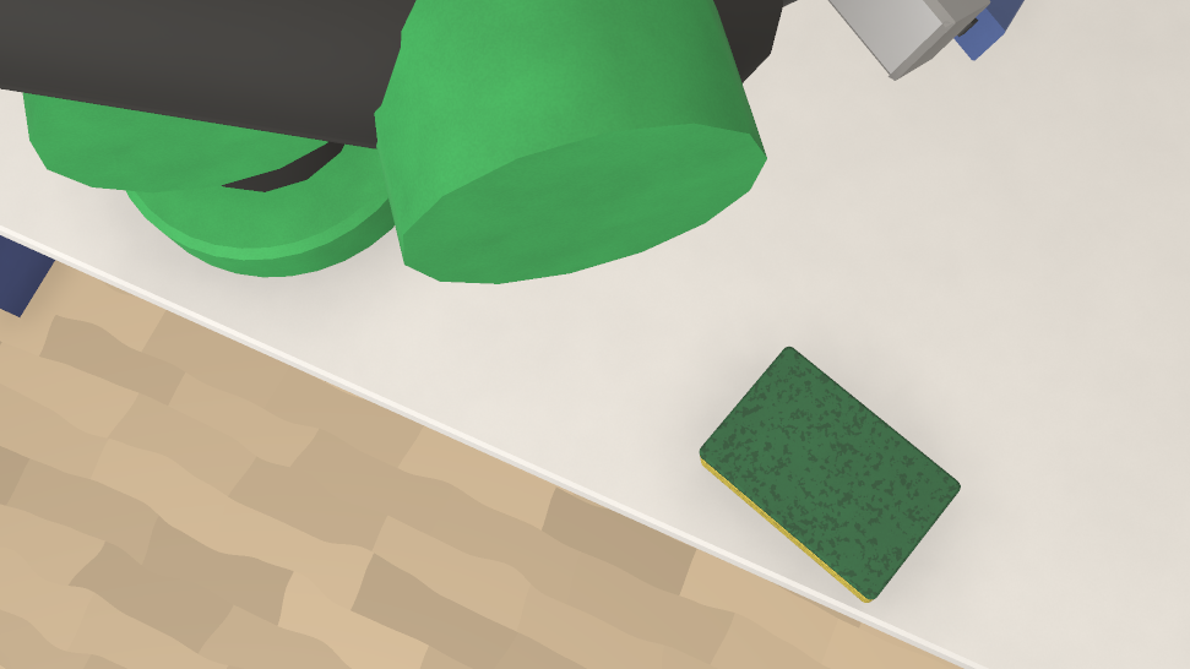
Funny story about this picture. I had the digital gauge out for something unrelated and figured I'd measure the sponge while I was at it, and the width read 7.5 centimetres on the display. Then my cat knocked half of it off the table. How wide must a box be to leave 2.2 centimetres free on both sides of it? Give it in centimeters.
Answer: 11.9 centimetres
